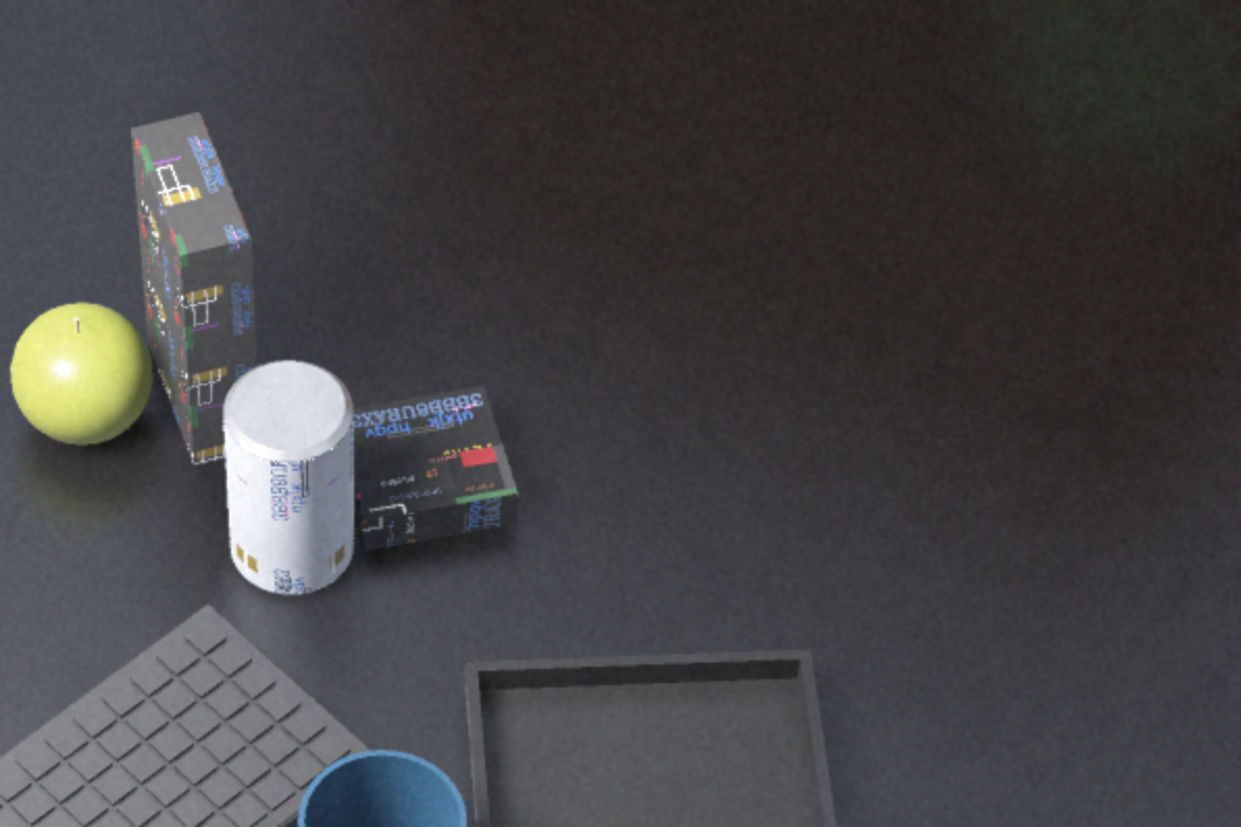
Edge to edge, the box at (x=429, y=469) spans 0.08 meters.
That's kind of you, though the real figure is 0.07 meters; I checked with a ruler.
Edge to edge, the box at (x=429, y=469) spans 0.07 meters.
